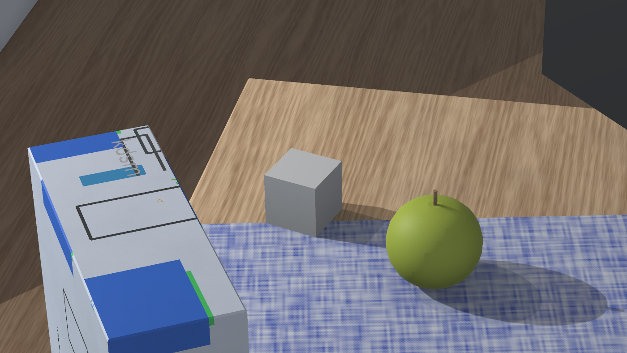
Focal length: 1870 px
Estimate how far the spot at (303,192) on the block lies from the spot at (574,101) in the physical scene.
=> 151.9 cm
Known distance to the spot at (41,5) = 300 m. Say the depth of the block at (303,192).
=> 120.7 cm
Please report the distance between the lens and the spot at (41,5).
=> 300 m can't be right. It looks like about 295.9 cm.
